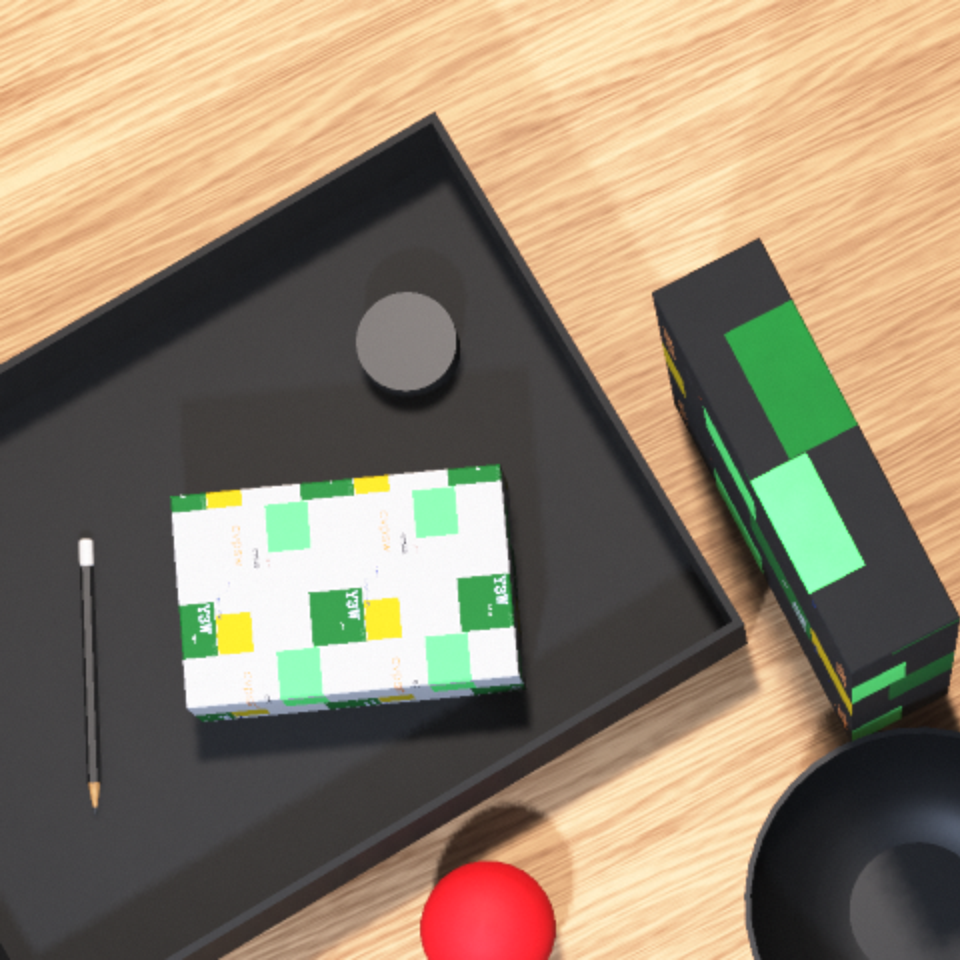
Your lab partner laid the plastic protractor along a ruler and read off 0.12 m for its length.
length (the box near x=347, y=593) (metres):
0.16
